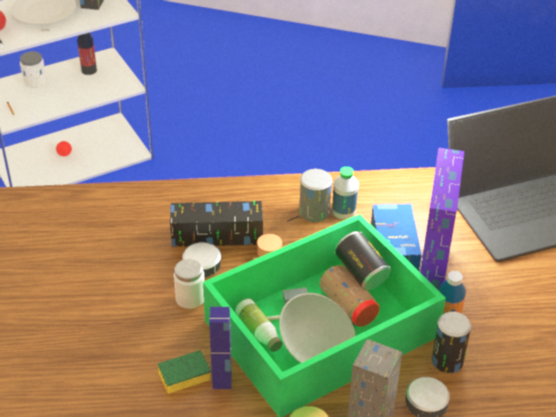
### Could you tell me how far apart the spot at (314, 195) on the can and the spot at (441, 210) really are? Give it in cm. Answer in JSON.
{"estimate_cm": 41}

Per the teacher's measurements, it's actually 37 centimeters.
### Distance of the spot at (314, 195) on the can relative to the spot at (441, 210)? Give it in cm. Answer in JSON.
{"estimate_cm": 37}

